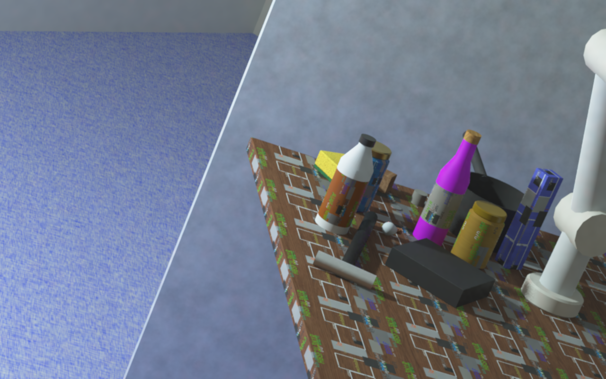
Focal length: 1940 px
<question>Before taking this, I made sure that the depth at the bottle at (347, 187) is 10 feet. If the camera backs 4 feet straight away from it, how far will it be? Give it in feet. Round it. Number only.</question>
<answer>14</answer>
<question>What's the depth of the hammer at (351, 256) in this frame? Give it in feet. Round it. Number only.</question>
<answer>10</answer>
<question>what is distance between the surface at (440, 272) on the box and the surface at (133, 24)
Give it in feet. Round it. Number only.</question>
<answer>10</answer>
